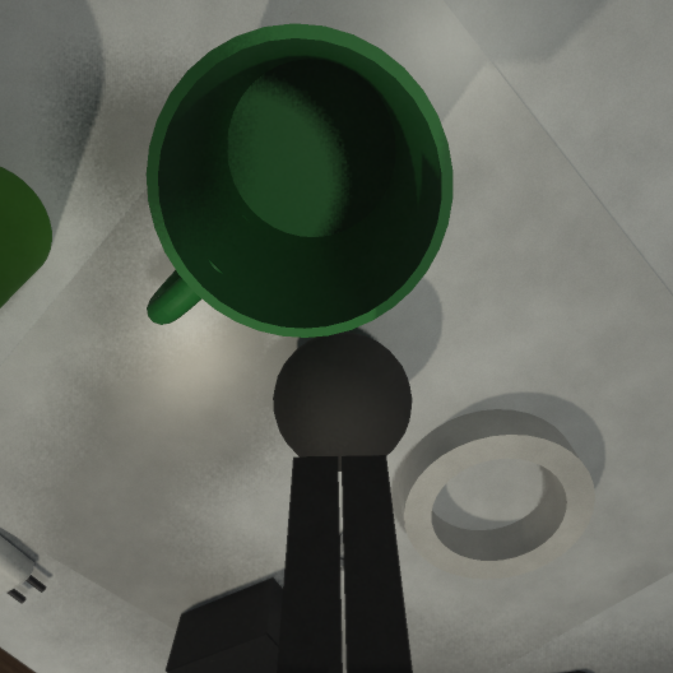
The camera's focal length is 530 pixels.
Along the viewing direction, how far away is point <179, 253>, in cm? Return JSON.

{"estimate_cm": 14.7}

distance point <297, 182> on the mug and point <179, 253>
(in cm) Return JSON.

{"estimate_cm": 10.7}

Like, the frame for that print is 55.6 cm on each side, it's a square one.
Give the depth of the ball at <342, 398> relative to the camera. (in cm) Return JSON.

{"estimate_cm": 22.3}

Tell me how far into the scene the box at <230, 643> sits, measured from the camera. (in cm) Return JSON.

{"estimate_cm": 32.4}

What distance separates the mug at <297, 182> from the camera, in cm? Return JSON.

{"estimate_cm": 24}

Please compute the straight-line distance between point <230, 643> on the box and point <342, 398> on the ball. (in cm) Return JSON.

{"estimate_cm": 20.3}

